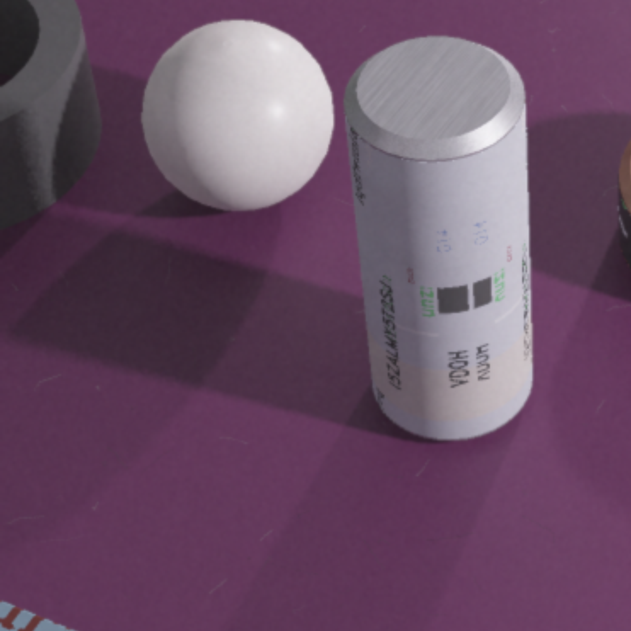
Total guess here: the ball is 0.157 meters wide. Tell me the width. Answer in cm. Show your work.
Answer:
Distance from the camera ≈ 80.6 cm
Endpoints: (143, 115), (332, 115)
Size in the image = 332 − 143 = 189 px
Focal length ≈ 2330 px
Actual size = distance from the camera × size in the image / focal length = 80.6 × 189 / 2330 = 6.5 cm
